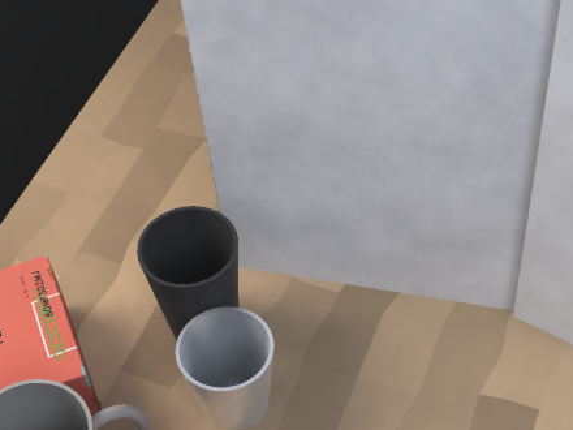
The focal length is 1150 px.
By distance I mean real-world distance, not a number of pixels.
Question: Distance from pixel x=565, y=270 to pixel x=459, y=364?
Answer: approx. 12 centimetres

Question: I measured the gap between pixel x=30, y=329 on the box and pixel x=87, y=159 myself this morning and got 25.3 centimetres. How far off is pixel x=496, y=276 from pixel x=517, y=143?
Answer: approx. 15.6 centimetres

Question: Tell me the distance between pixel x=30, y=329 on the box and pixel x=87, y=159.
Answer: 25.3 centimetres

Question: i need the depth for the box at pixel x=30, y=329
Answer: approx. 87.1 centimetres

